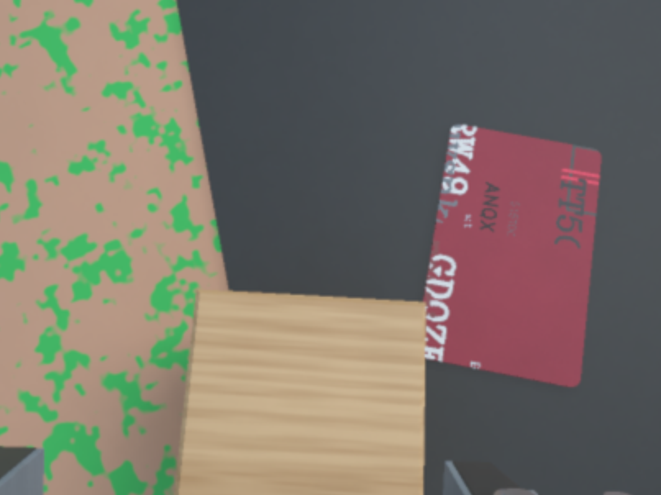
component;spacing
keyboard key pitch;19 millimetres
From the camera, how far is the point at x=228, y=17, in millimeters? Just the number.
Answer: 257
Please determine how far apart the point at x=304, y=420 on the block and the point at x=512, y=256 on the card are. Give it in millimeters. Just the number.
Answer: 107
